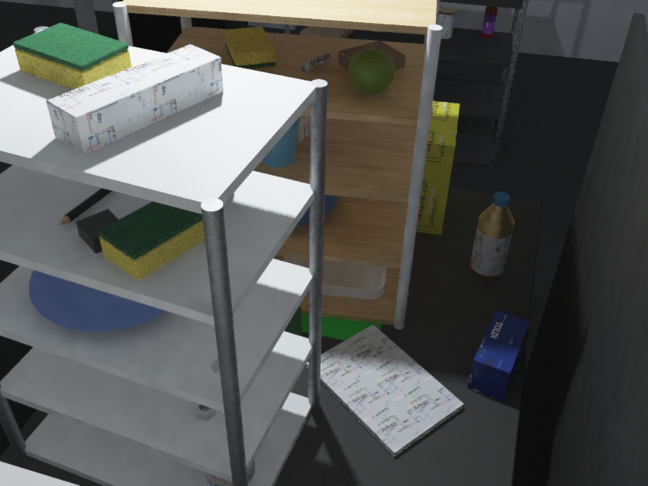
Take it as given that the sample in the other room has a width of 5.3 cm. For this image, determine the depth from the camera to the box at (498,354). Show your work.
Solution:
Physical span ≈ 6.5 cm
Edge pixels: (479, 346), (517, 361)
Span in pixels = √((517 - 479)² + (361 - 346)²) = 41 px
Focal length ≈ 710 px
Depth = focal length × physical span / span in pixels = 710 × 6.5 / 41 = 112.6 cm
